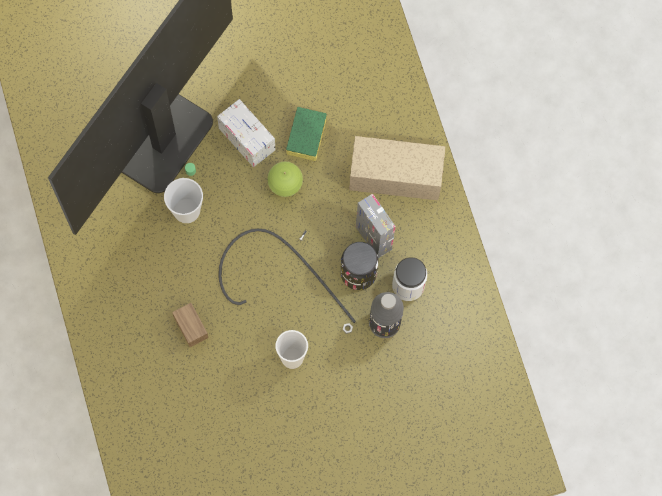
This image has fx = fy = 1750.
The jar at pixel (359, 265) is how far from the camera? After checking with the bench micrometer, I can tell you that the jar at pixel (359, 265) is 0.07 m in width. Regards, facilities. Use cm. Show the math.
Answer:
Actual size = 7.0 cm (from the question)
Edge pixels: (340, 264), (376, 266)
Apparent size = √((376 - 340)² + (266 - 264)²) = 36 px
Distance = focal length · actual size / apparent size = 1750 · 7.0 / 36 = 340.3 cm
